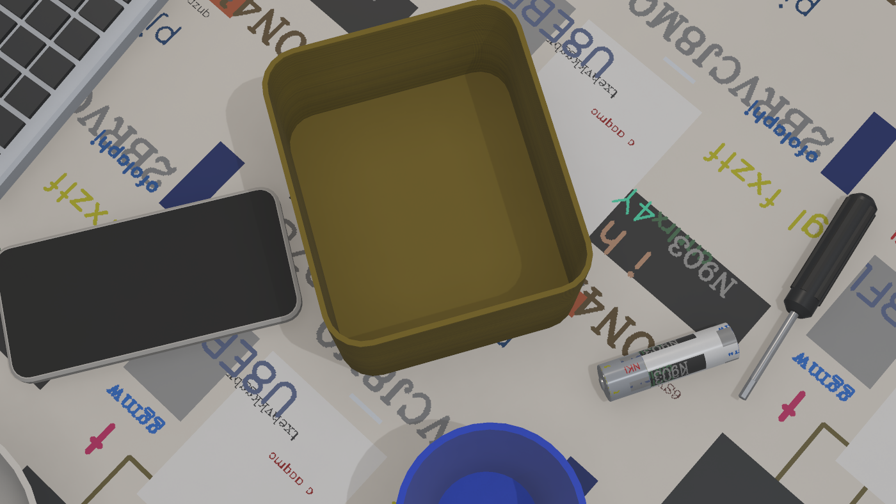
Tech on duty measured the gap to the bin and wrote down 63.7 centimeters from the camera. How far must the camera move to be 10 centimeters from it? 53.7 centimeters
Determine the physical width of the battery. 1.8 centimeters
